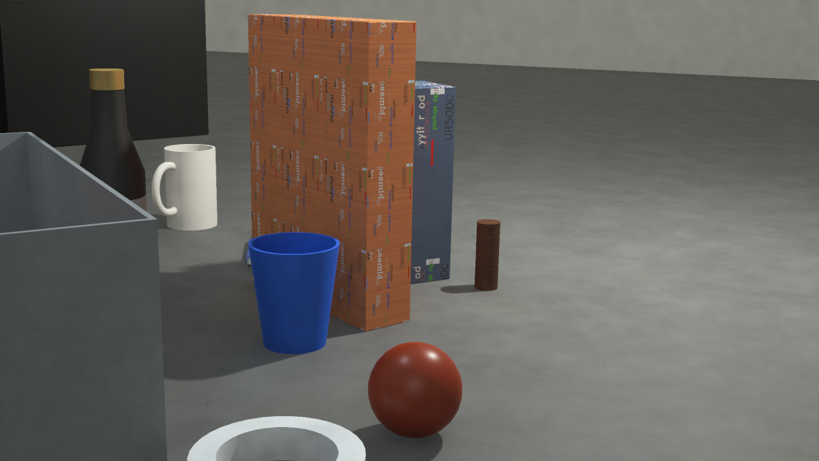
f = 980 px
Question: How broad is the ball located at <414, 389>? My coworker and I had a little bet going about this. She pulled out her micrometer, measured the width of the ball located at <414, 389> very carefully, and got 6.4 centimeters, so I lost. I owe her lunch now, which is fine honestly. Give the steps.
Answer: Real size = 6.4 cm (given)
There's nothing to calculate: the width is 6.4 cm.
